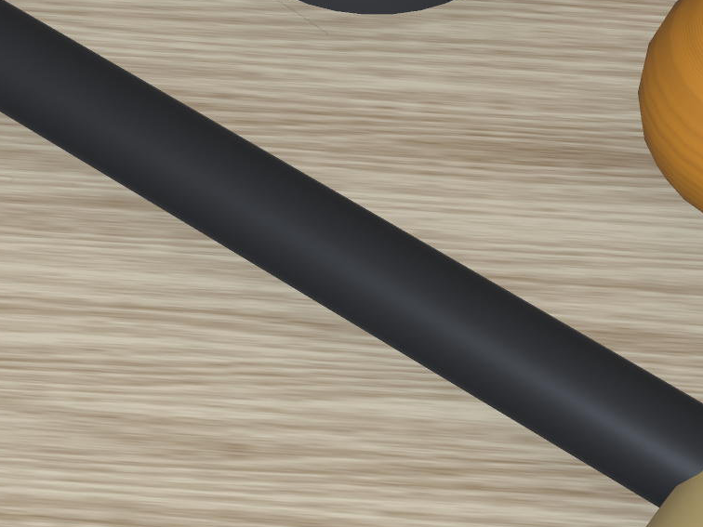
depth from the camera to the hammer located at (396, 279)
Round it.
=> around 47 cm
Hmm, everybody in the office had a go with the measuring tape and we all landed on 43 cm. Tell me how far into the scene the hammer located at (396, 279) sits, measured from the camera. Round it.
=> 43 cm
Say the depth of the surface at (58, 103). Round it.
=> around 46 cm
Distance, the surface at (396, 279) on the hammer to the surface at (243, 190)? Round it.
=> around 4 cm
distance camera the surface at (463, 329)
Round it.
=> around 42 cm
